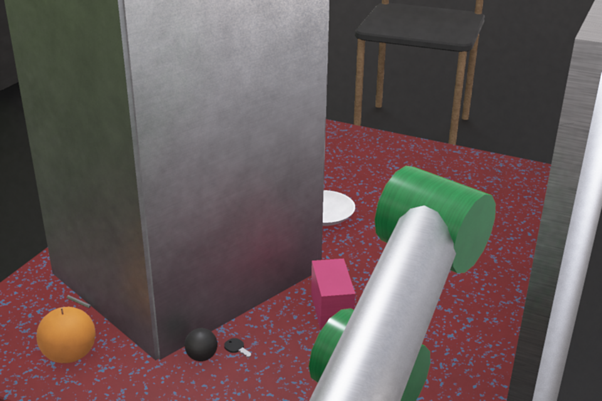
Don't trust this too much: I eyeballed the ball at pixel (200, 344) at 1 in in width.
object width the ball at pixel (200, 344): 1.7 in
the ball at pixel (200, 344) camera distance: 41.9 in
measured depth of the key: 43.7 in
